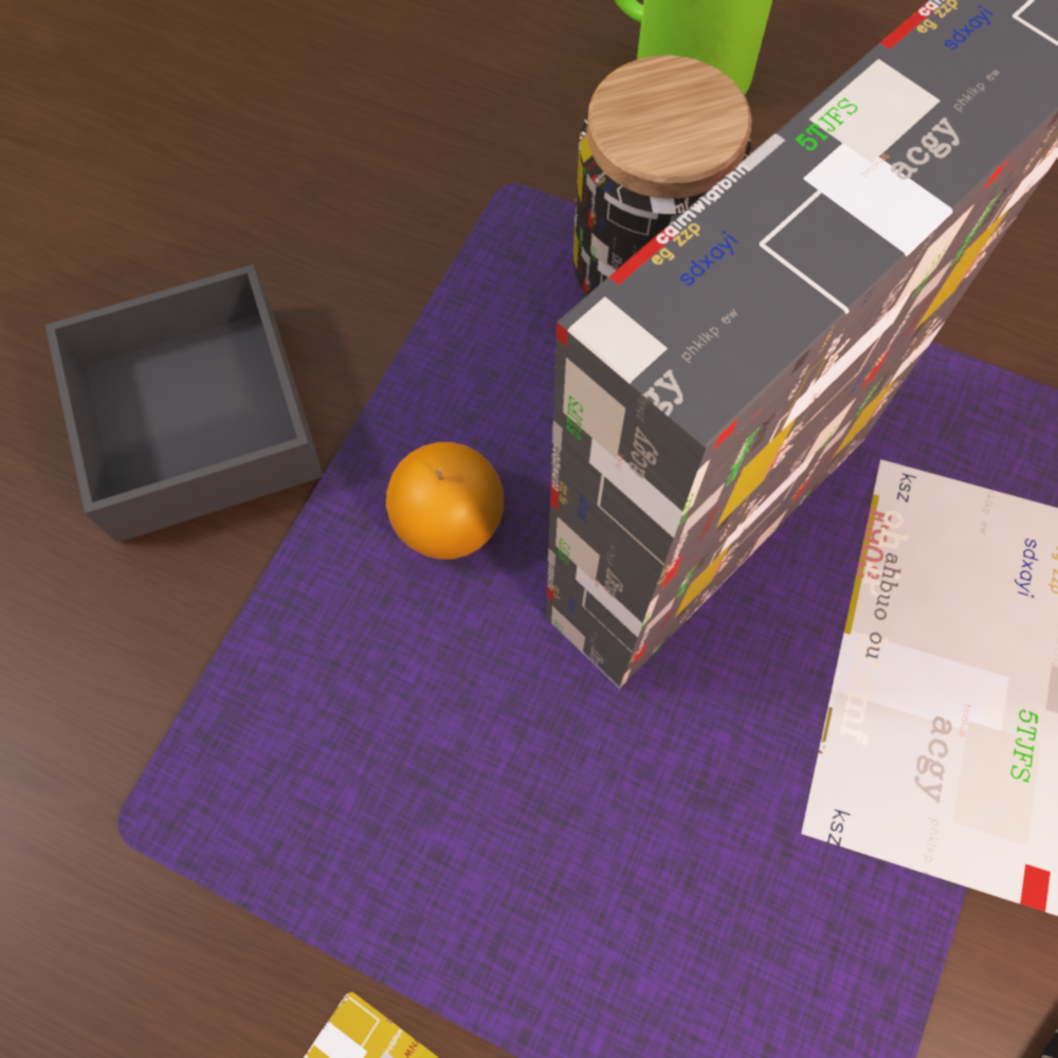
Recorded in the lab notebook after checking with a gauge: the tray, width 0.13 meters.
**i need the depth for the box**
0.294 meters

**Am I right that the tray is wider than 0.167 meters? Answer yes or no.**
no

